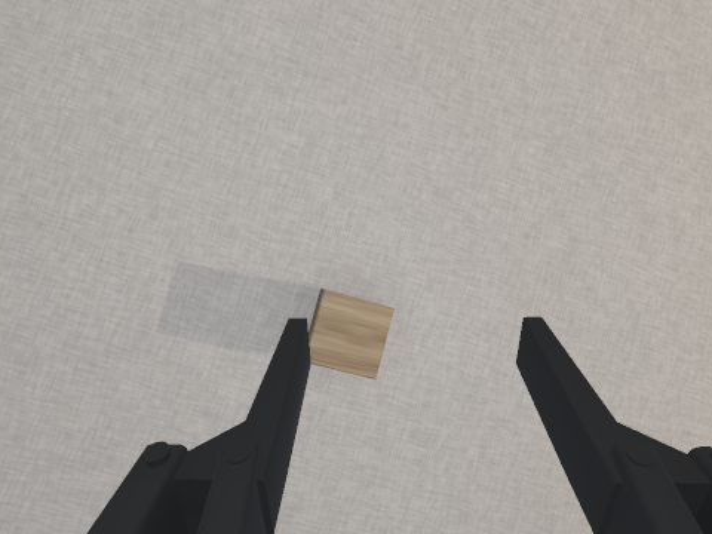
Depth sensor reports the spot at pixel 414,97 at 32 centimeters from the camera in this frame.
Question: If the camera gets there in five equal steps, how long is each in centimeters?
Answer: 6.4

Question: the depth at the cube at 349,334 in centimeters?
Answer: 26.3

